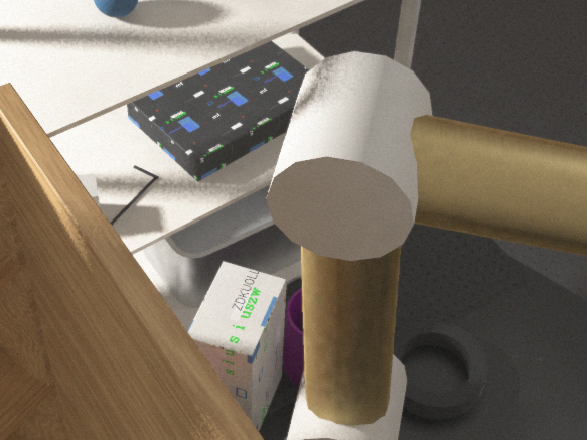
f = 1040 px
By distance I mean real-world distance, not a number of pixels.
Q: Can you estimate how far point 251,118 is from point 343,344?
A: 34.2cm
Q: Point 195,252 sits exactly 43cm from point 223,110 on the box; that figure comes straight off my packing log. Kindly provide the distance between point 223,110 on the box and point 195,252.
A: 43cm
